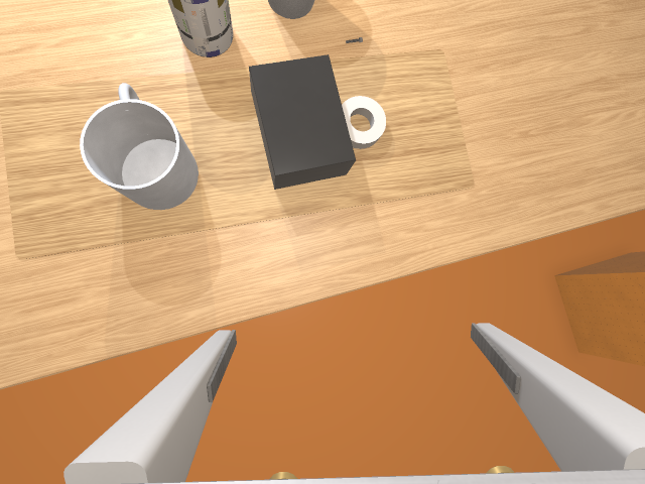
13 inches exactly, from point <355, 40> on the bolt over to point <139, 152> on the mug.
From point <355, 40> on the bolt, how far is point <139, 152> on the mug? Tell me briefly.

Straight-line distance, point <355, 40> on the bolt to point <139, 152> on the mug: 13 inches.

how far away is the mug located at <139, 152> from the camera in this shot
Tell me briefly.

Relative to the camera, the mug located at <139, 152> sits at a depth of 18.1 inches.

